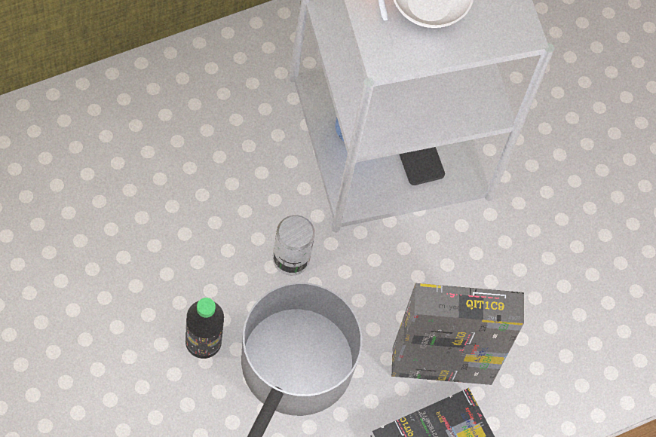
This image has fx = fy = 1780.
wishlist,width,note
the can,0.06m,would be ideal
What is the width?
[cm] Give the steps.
Distance from the camera ≈ 303.8 cm
Endpoints: (274, 241), (311, 249)
Apparent size = √((311 - 274)² + (249 - 241)²) = 38 px
Physical size = distance from the camera · apparent size / focal length = 303.8 · 38 / 1780 = 6.5 cm
